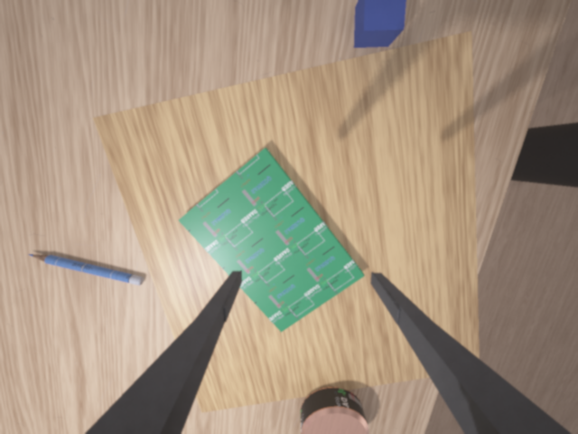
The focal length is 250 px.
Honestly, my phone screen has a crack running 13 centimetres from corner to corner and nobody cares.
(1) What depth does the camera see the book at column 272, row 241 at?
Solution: It's about 26.6 centimetres away.
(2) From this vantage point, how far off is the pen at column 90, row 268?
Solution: The pen at column 90, row 268 sits about 27.9 centimetres away.
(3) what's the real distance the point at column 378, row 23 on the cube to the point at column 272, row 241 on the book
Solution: Looks like 21.6 centimetres.
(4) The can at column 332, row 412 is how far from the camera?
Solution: It's 29.4 centimetres away.
